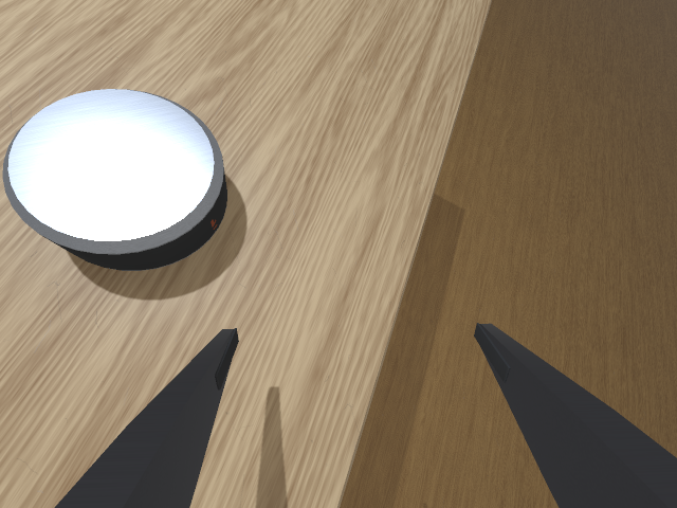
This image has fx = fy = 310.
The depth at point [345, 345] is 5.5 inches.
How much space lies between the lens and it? 5.5 inches
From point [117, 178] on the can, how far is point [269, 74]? 4.3 inches
